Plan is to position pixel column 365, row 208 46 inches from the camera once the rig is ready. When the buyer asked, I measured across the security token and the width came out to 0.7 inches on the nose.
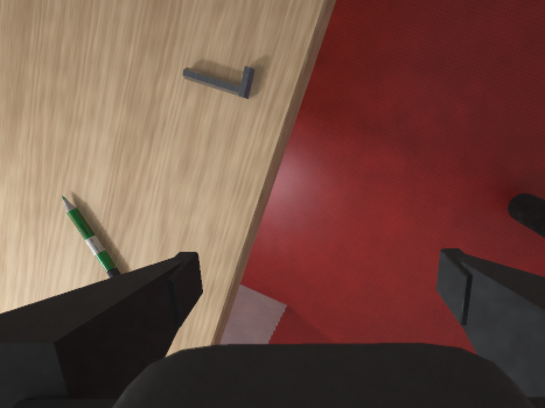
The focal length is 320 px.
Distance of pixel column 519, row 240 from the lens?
about 36.1 inches
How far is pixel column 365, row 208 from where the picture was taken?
about 41.2 inches
